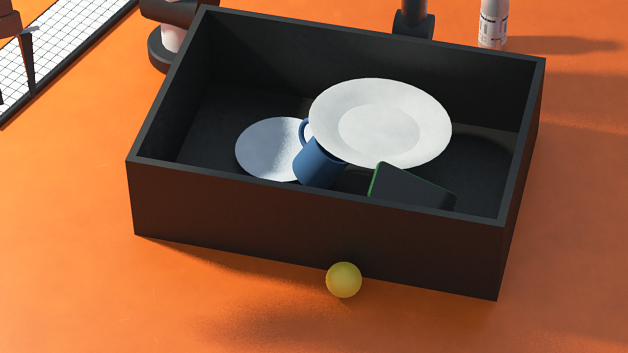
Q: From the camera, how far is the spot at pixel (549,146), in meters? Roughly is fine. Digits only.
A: 2.9
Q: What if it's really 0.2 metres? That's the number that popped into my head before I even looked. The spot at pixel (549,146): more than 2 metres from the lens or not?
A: Yes
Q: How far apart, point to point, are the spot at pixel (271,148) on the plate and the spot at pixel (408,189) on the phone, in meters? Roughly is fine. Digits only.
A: 0.3
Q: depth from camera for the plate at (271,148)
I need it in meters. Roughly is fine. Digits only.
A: 2.9
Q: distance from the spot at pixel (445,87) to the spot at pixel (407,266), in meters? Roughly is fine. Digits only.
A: 0.4
